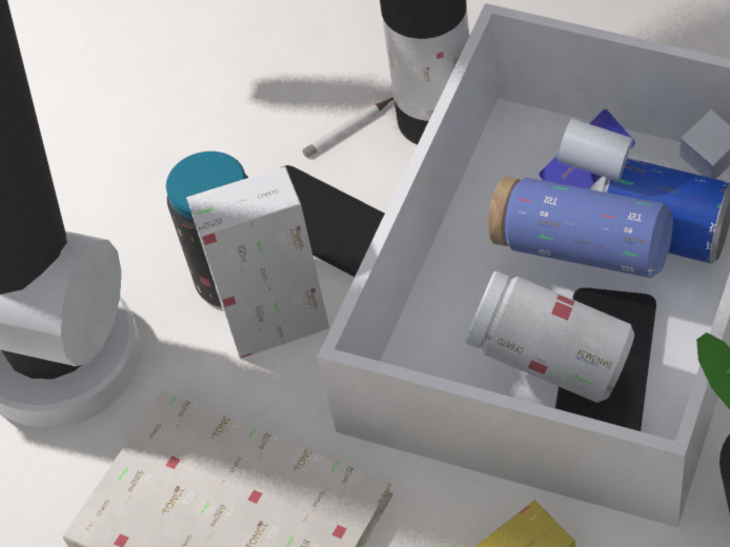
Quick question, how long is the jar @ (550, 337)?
Estimated 0.13 meters.
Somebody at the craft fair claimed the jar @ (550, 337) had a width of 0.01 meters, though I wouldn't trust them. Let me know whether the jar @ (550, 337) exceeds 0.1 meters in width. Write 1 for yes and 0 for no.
0
